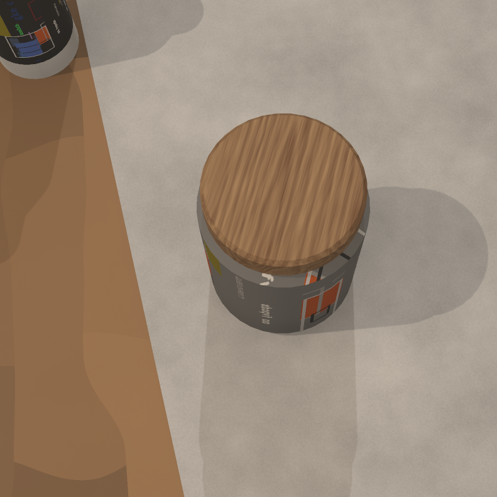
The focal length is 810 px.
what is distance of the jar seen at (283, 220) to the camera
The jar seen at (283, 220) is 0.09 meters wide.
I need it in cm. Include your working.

Real size ≈ 9.0 cm (from the question)
Endpoints: (198, 223), (367, 223)
Size in the image = 367 − 198 = 169 px
Distance from the camera = focal length × real size / size in the image = 810 × 9.0 / 169 = 43.1 cm
